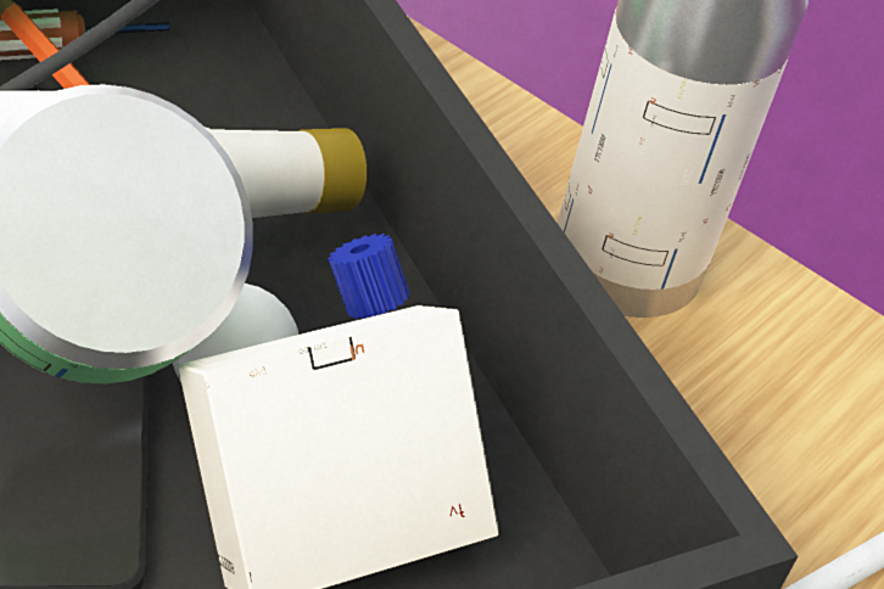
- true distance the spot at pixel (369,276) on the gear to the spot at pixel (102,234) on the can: 88 mm
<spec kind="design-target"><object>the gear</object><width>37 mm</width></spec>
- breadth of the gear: 20 mm
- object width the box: 85 mm
